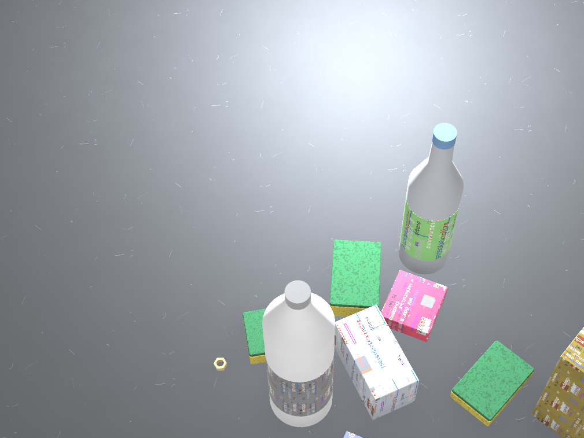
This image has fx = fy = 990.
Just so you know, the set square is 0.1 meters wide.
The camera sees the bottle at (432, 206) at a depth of 1.3 meters.
